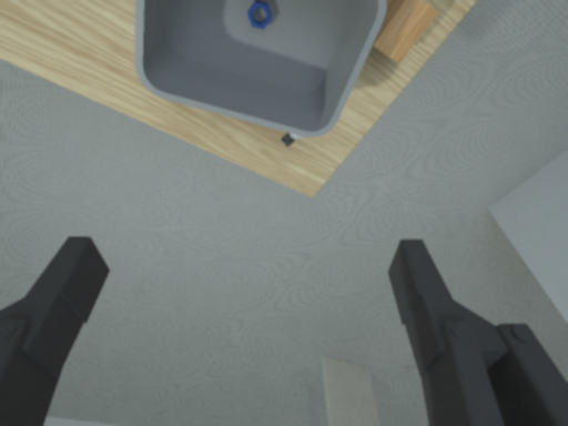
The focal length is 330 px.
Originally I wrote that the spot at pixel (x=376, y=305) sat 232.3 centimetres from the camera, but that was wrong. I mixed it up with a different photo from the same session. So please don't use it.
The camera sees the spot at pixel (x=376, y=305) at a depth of 211 centimetres.
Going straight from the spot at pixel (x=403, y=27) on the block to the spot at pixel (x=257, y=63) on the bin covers 13.8 centimetres.
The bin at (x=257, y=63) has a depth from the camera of 33.4 centimetres.
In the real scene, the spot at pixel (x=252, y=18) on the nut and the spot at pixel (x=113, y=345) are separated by 266.8 centimetres, point to point.
